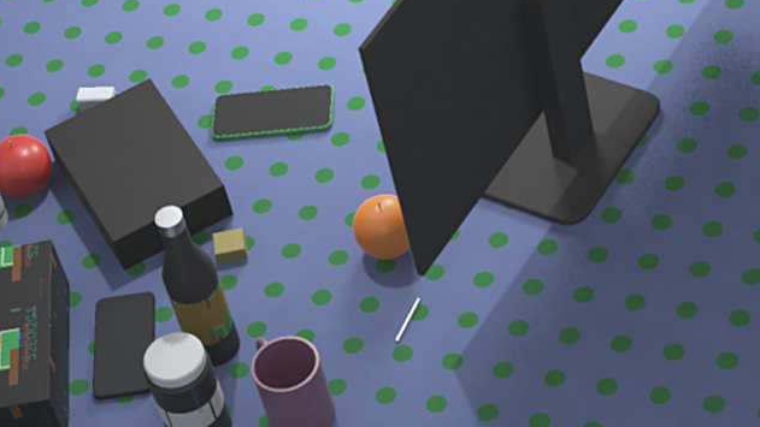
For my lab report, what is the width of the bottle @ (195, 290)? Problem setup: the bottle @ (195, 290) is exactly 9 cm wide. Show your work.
Real size: about 9.0 cm, as given
Answer: 9.0 cm
